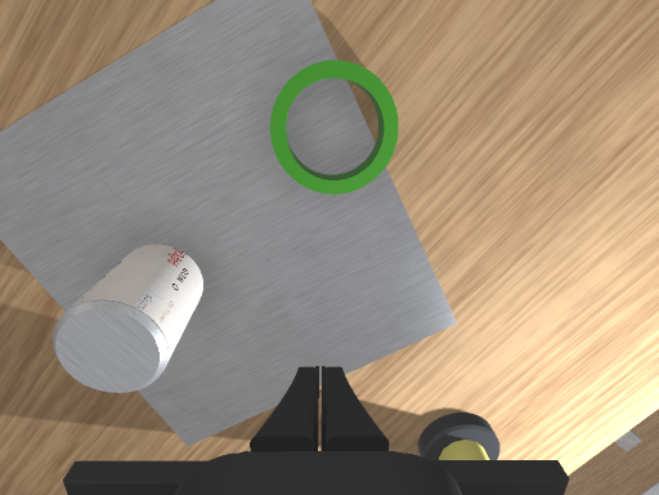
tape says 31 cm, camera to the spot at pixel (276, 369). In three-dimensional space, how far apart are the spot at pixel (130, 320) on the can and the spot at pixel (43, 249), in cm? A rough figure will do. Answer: 12 cm
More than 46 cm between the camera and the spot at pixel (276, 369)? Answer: No
